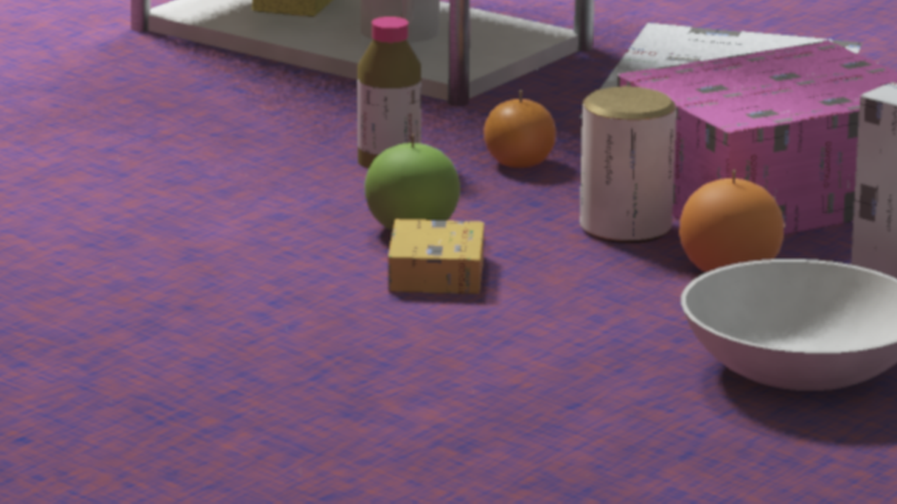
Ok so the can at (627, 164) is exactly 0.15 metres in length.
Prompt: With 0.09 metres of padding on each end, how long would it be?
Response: 0.33 metres.

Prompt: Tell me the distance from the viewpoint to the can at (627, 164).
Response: 3.13 metres.

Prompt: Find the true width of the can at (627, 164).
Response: 0.09 metres.

